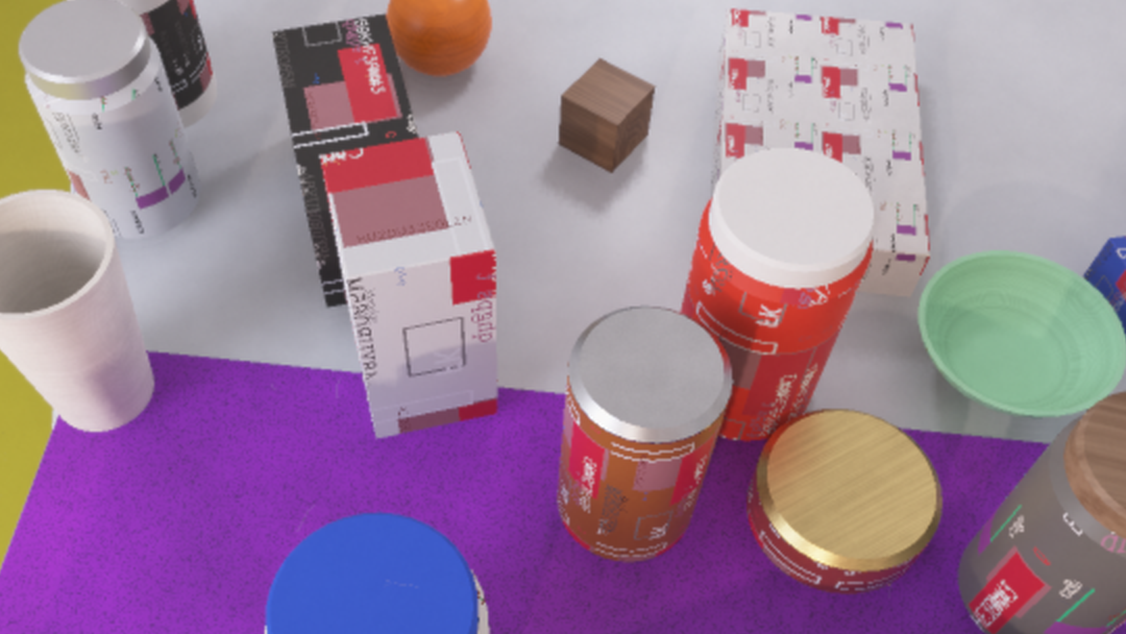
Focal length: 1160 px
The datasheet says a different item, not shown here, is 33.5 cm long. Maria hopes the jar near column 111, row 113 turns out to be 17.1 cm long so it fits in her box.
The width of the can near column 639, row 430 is 6.1 cm.
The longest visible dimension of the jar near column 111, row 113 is 12.7 cm.
